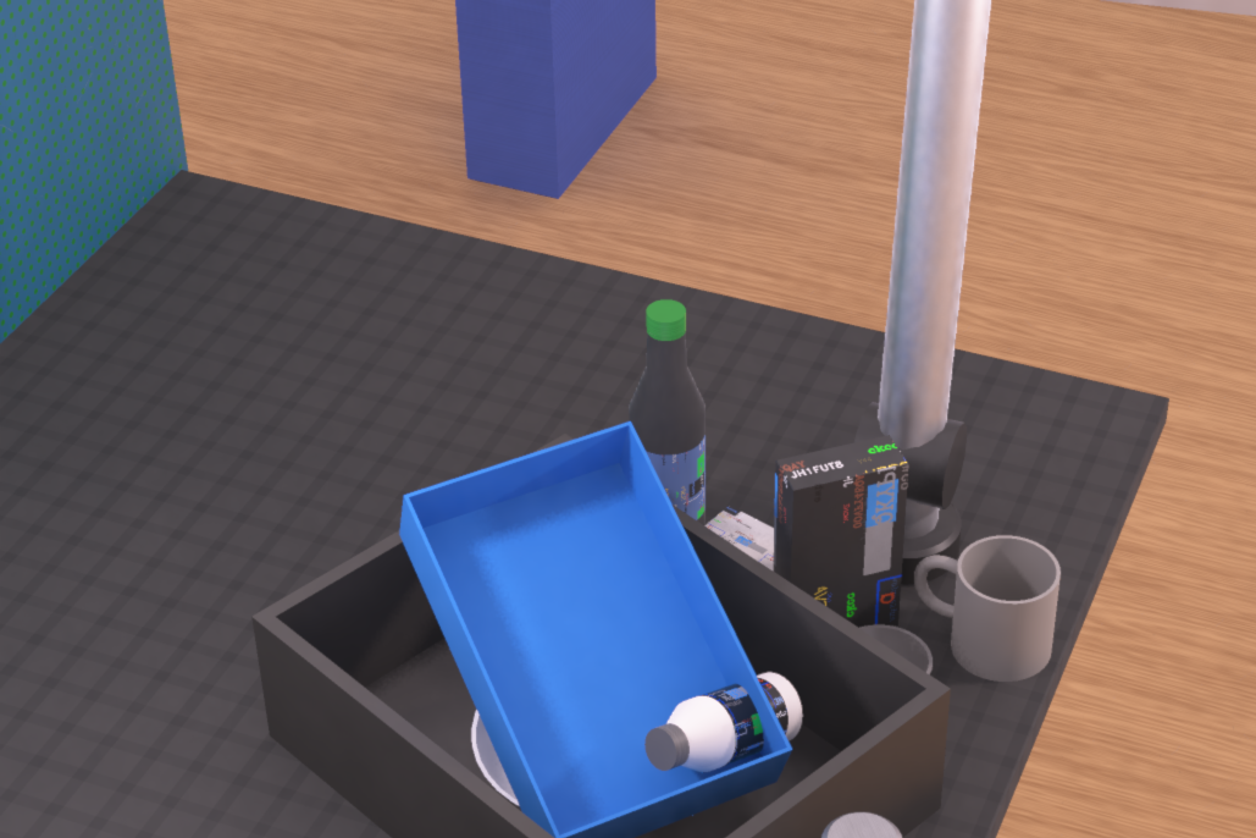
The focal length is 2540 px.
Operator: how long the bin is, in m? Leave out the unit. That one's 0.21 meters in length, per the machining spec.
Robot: 0.21
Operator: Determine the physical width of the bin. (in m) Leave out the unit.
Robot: 0.14
